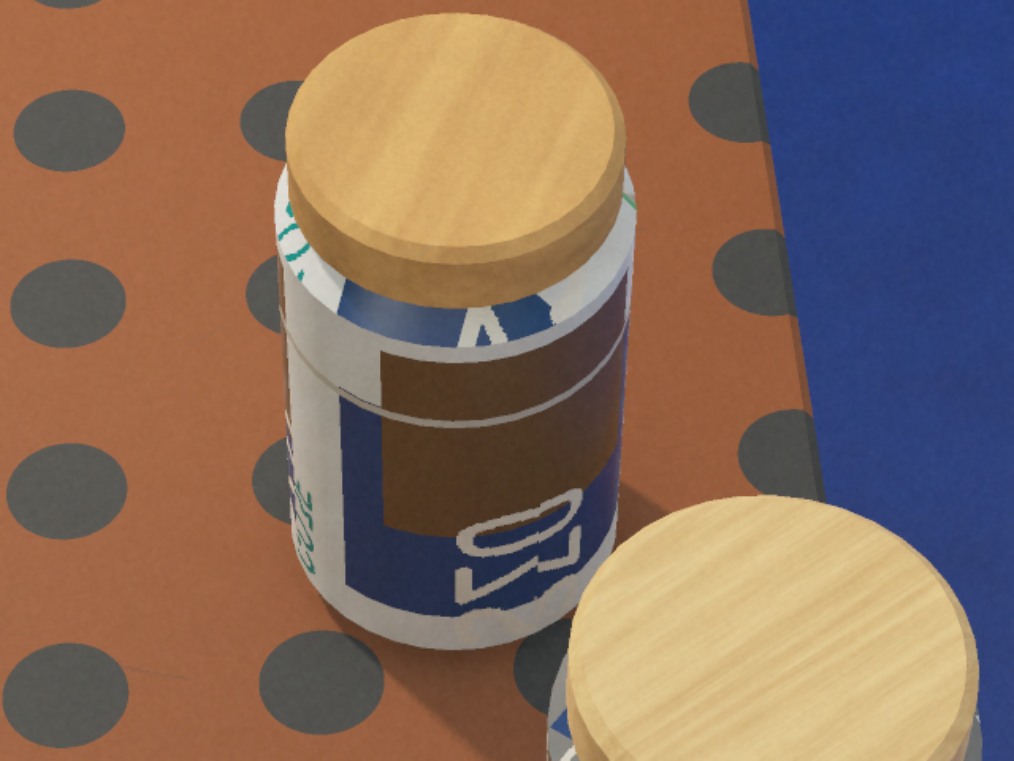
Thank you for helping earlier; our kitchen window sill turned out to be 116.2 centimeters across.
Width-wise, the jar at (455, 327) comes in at 5.9 centimeters.
